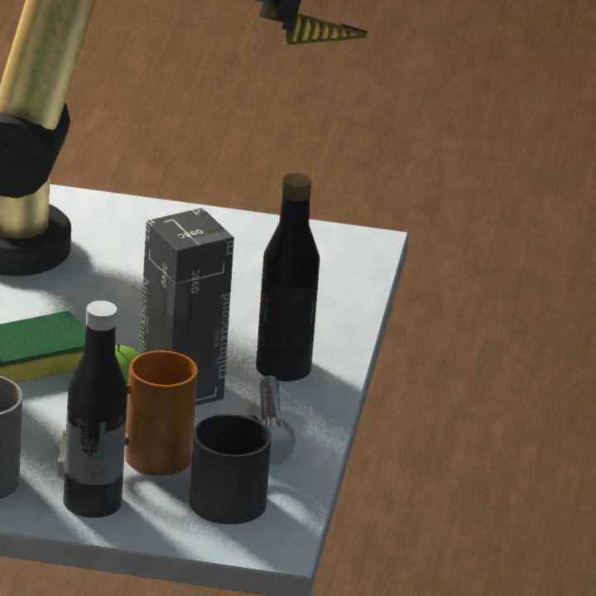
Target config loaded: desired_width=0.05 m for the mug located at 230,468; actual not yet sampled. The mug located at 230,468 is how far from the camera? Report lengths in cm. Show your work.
Actual size ≈ 7.9 cm
Edge pixels: (191, 466), (268, 471)
Size in pixels = √((268 − 191)² + (471 − 466)²) = 77 px
Focal length ≈ 4400 px
Depth = focal length × actual size / size in pixels = 4400 × 7.9 / 77 = 451.4 cm
